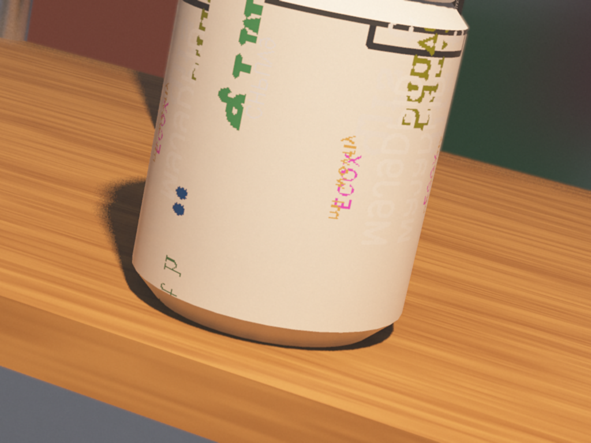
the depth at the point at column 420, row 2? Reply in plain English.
The camera sees the point at column 420, row 2 at a depth of 28.7 cm.

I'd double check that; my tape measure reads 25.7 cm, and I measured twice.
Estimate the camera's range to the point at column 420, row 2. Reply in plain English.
Along the camera's viewing axis, the point at column 420, row 2 is 25.7 cm out.

